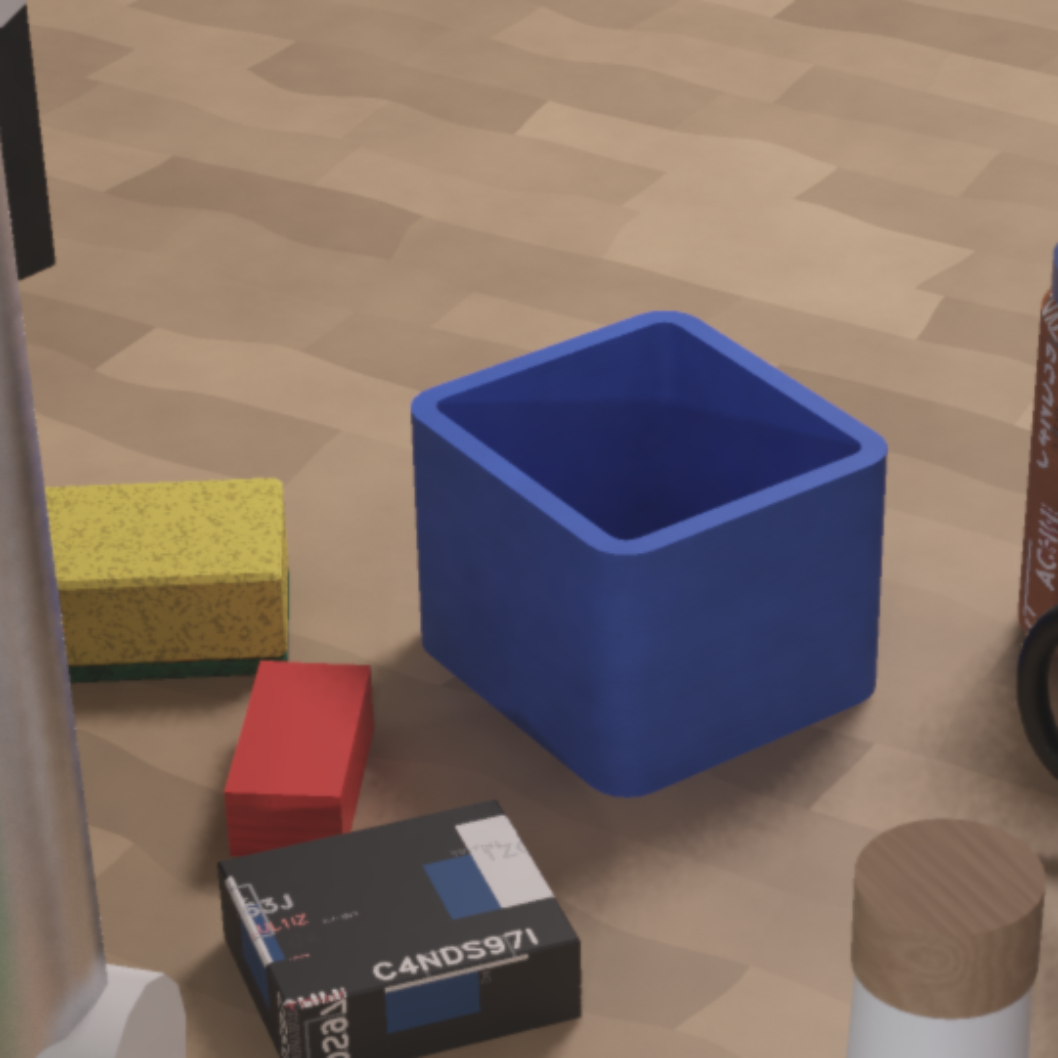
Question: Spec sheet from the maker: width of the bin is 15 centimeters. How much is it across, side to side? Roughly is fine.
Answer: 15 centimeters, as you mentioned.

